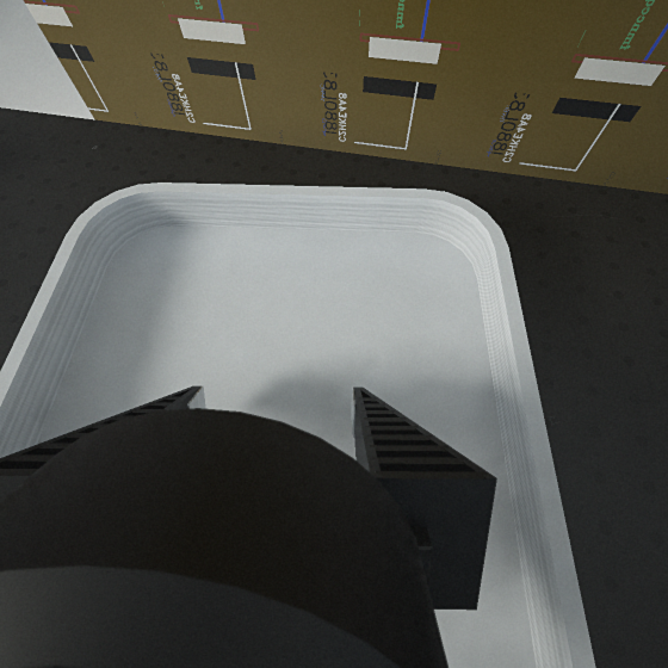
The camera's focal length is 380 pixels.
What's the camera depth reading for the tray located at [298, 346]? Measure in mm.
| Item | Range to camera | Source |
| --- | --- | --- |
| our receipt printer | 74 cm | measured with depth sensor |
181
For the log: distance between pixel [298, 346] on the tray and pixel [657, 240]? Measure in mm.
210
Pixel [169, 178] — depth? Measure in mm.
239
